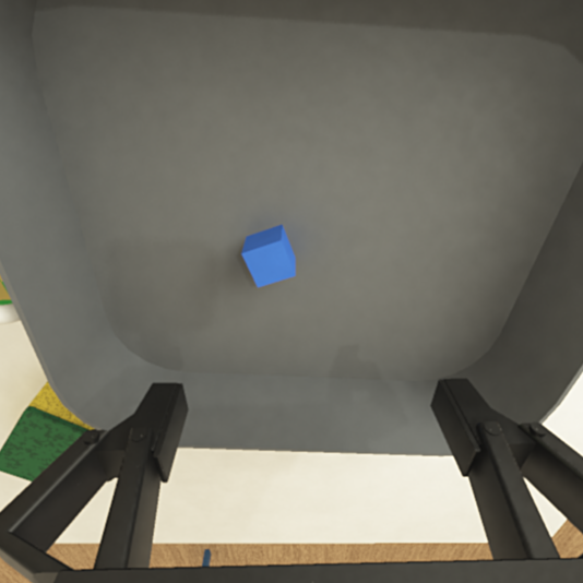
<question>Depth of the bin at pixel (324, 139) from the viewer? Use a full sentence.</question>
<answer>The bin at pixel (324, 139) sits 18.3cm from the camera.</answer>
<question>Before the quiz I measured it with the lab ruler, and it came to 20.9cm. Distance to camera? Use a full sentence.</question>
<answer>The bin at pixel (324, 139) has a depth from the camera of 20.9cm.</answer>
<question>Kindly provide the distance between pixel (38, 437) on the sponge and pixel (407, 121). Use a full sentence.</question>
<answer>Taking depth into account, pixel (38, 437) on the sponge and pixel (407, 121) are 38.7cm apart.</answer>
